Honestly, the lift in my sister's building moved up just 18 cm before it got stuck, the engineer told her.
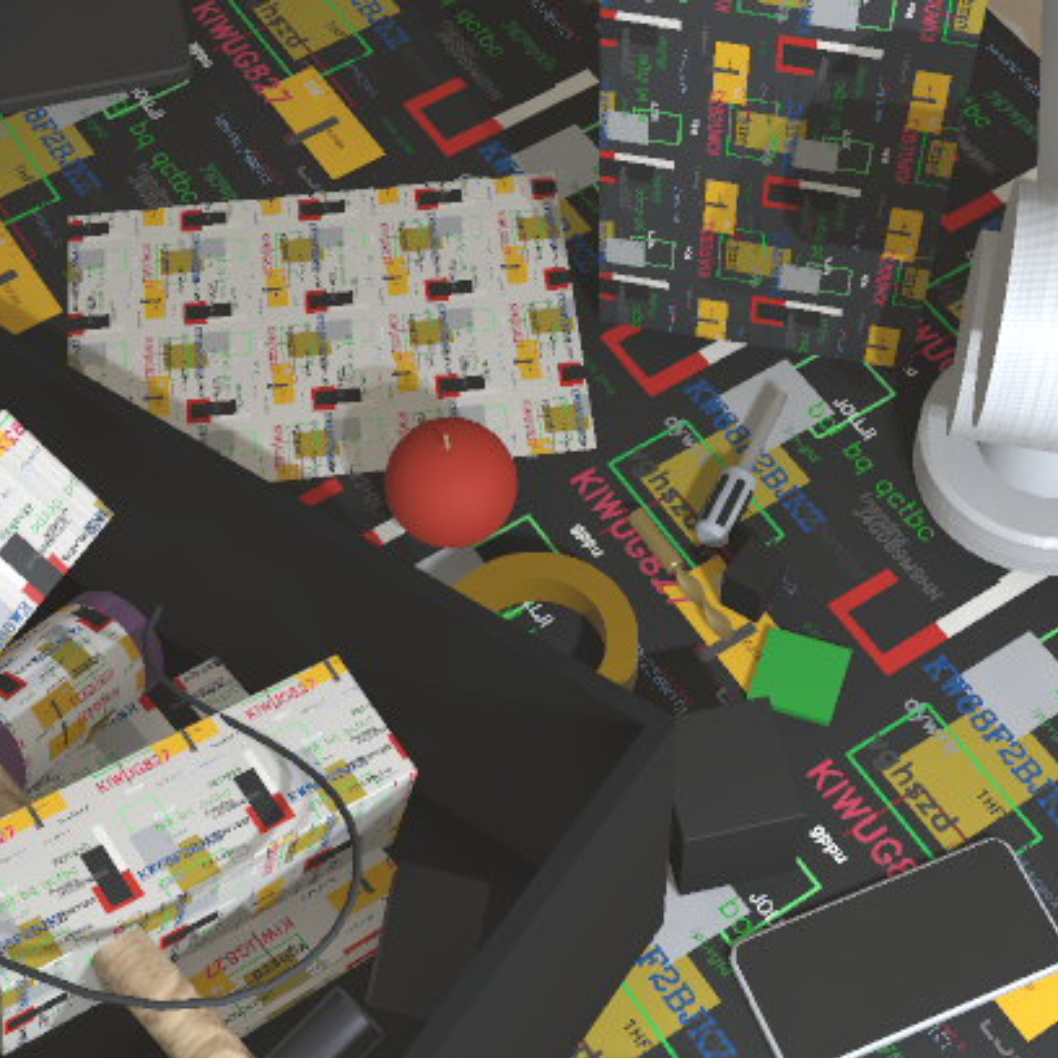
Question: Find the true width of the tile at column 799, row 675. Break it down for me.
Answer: Depth: about 112.5 cm
Edges: (757, 663), (839, 688)
Size in the image = sqrt((839 - 757)^2 + (688 - 663)^2) = 86 px
Focal length: about 2110 px
Real size = depth * size in the image / focal length = 112.5 * 86 / 2110 = 4.6 cm
